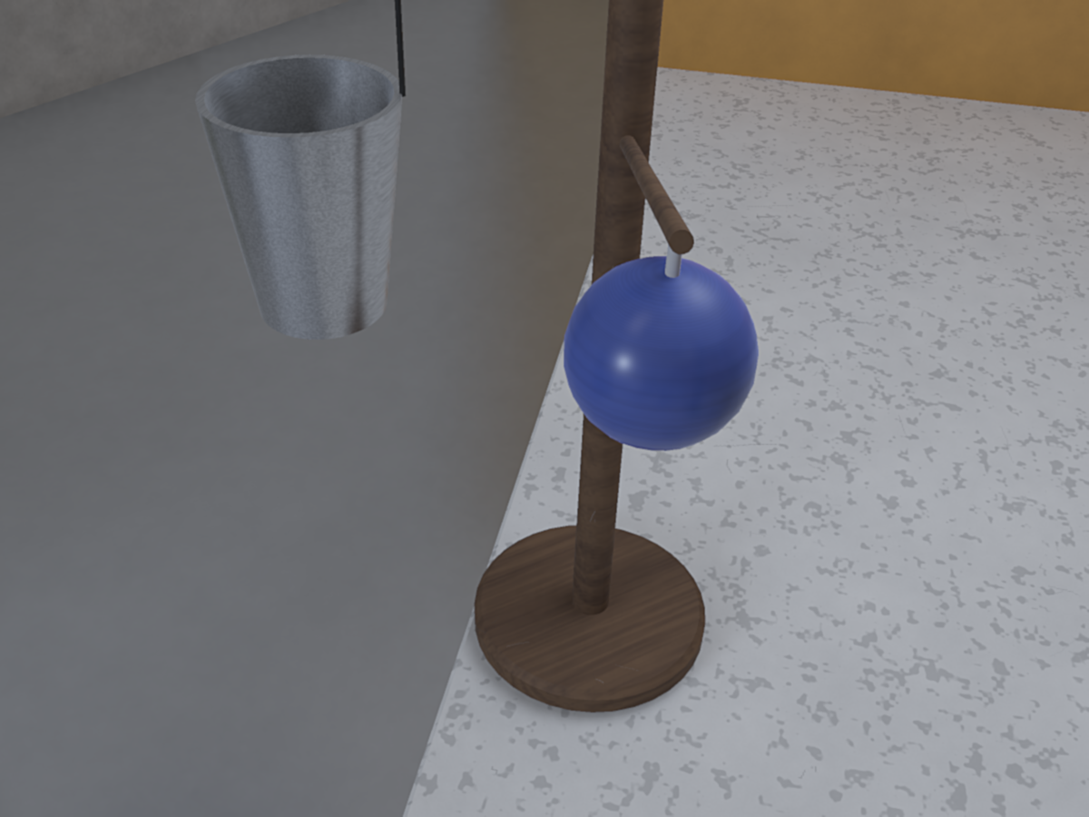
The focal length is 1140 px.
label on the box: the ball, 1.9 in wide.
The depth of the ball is 10.7 in.
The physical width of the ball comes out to 1.9 in.
